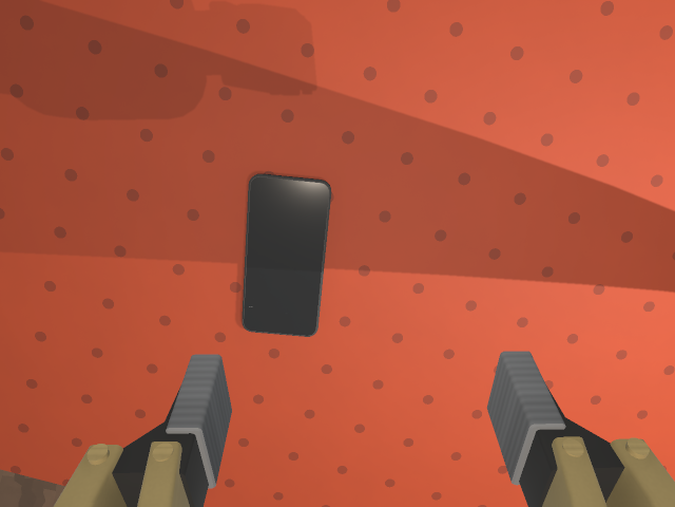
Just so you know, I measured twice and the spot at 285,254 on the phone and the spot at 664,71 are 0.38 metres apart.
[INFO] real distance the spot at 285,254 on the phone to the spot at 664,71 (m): 0.38
